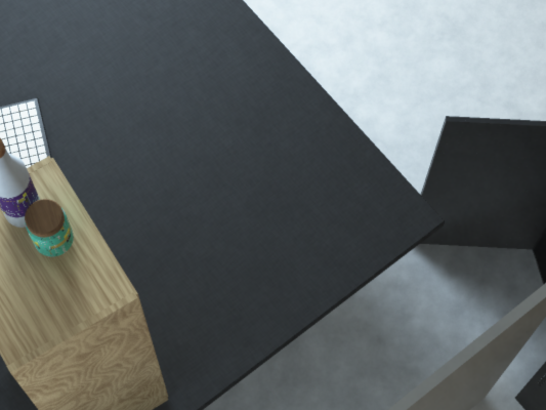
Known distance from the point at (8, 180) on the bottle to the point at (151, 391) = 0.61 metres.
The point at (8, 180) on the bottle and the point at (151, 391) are 0.61 metres apart.
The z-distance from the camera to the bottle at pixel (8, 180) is 1.44 metres.
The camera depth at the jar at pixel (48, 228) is 1.48 metres.
